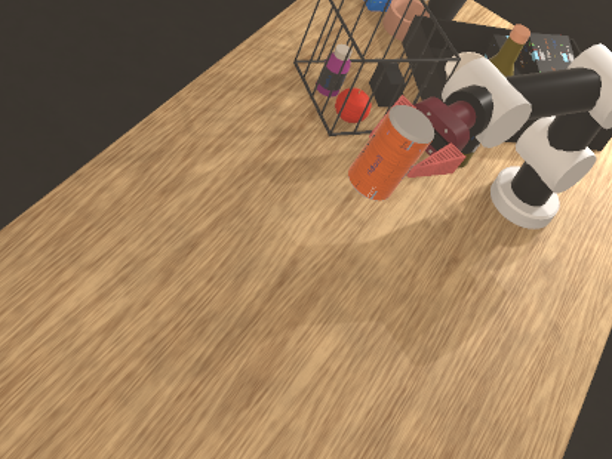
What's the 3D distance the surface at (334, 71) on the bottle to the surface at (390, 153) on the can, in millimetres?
Straight line: 528 millimeters.
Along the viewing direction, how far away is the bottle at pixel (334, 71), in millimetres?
I'd estimate 1688 millimeters.
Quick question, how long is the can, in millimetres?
Approximately 130 millimeters.
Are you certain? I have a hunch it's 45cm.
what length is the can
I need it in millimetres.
It's 130 millimeters long.
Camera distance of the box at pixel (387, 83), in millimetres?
Depth: 1726 millimeters.
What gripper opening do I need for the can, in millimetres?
Looks like 60 millimeters.
